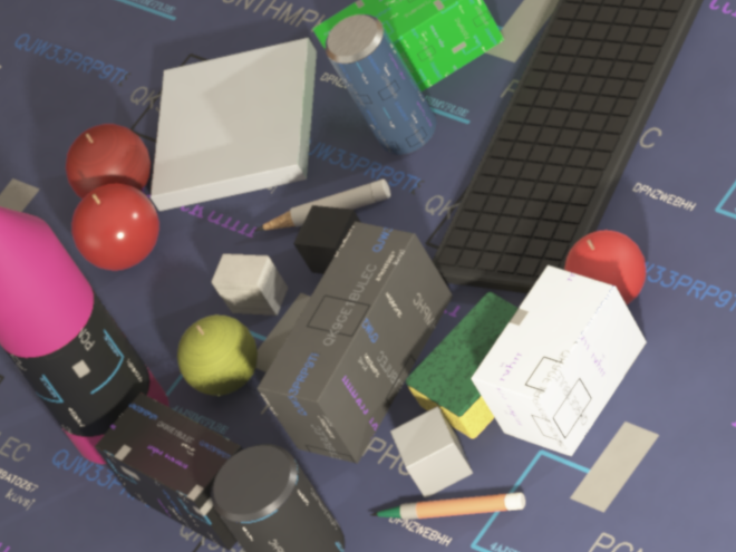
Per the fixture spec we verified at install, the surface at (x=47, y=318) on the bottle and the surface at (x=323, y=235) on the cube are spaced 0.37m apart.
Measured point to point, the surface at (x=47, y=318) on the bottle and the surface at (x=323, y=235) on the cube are 0.37m apart.
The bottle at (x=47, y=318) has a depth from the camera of 4.76m.
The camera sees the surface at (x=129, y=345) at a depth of 4.9m.
